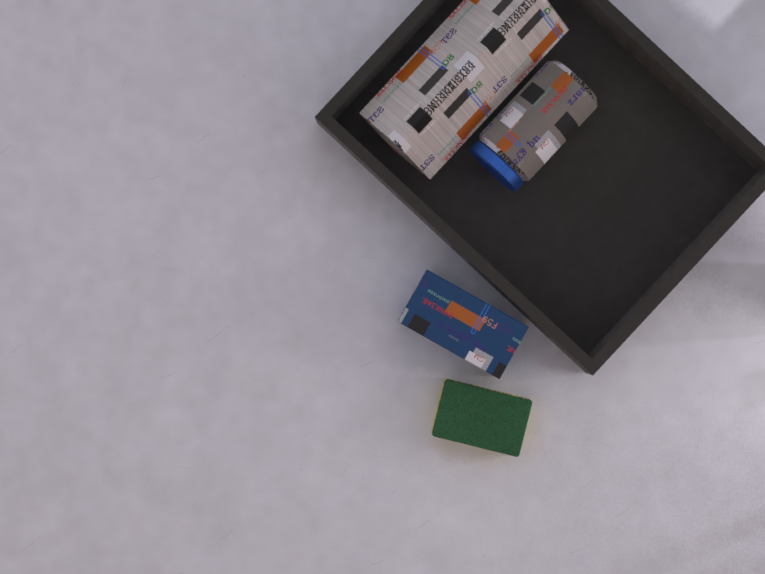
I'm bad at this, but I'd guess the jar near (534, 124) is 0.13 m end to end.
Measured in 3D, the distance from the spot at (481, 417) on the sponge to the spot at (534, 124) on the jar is 0.32 m.
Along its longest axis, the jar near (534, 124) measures 0.14 m.
